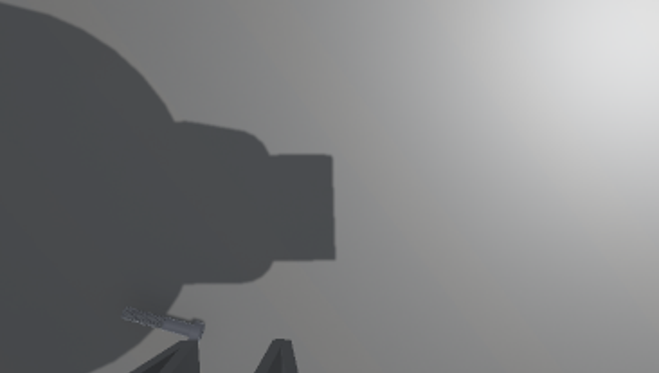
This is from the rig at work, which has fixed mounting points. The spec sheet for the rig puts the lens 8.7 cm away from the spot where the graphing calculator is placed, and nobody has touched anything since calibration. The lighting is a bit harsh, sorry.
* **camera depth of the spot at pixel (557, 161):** 15.9 cm
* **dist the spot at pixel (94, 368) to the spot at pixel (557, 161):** 12 cm
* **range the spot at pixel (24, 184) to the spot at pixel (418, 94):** 9.2 cm
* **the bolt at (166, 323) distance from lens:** 18 cm
